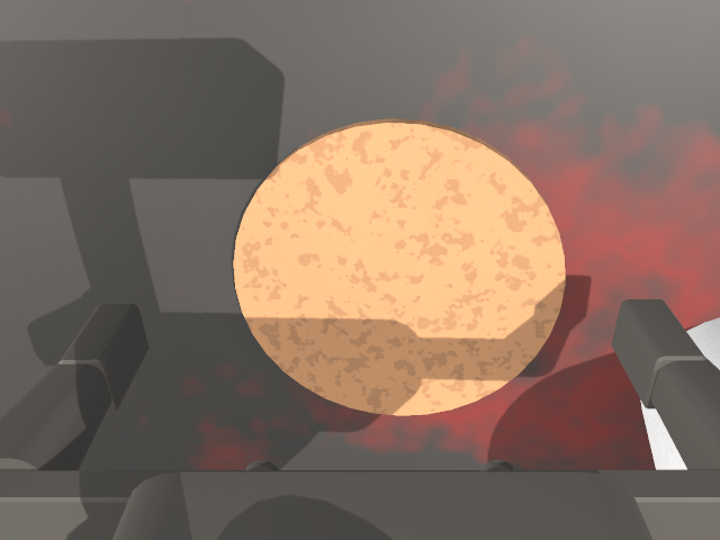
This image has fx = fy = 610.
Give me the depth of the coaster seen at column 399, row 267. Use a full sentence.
The distance between the lens and the coaster seen at column 399, row 267 is 15.8 cm.
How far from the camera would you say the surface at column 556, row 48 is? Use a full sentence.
Measured from the camera, the surface at column 556, row 48 is 13.4 cm away.
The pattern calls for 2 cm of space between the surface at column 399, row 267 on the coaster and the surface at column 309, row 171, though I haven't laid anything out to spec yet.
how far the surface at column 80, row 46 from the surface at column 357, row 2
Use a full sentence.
Measured in 3D, the distance from the surface at column 80, row 46 to the surface at column 357, row 2 is 6.7 cm.
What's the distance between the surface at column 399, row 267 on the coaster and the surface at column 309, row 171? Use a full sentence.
Taking depth into account, the surface at column 399, row 267 on the coaster and the surface at column 309, row 171 are 3.4 cm apart.
